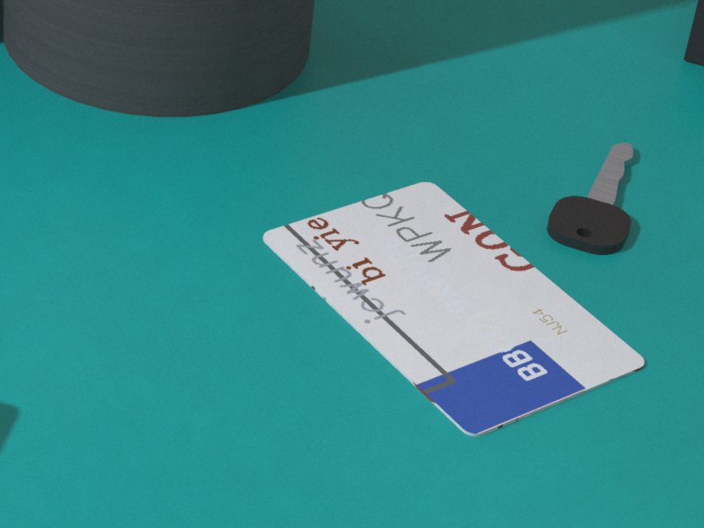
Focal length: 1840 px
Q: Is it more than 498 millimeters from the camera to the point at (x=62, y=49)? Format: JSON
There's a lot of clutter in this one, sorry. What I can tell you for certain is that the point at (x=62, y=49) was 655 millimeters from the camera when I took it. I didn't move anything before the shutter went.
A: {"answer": true}
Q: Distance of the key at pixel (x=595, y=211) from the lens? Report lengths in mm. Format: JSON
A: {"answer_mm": 635}
